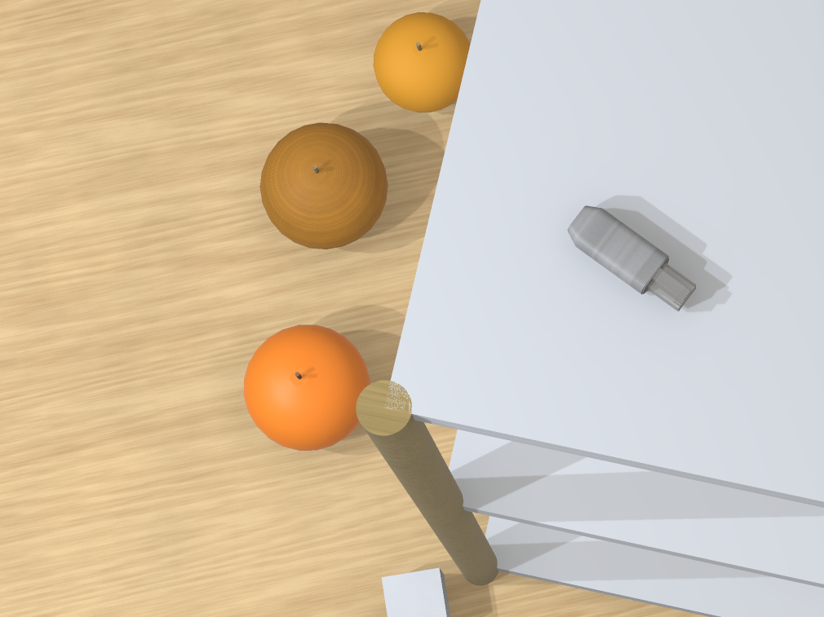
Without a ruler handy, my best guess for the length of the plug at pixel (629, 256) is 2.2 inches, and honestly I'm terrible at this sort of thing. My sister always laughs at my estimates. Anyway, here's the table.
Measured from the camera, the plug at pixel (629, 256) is 41.9 inches away.
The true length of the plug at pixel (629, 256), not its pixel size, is 2.1 inches.
